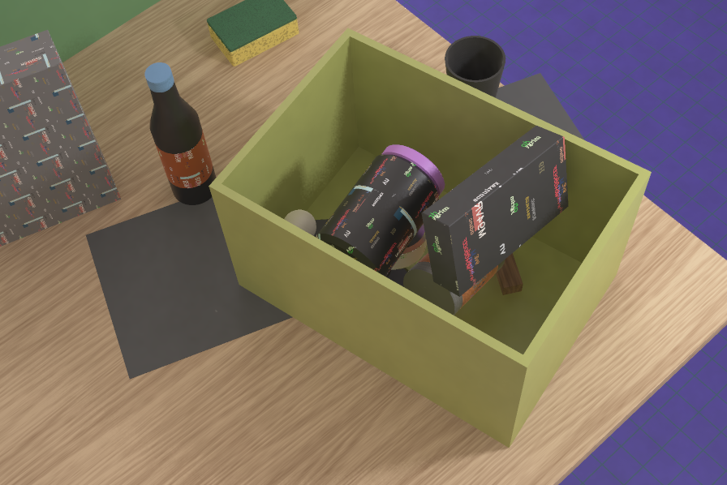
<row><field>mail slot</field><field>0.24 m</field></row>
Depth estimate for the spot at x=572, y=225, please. 1.219 m
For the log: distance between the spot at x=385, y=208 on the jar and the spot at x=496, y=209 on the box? 0.119 m
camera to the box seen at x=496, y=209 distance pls 1.054 m
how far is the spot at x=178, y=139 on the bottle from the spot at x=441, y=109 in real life 0.312 m
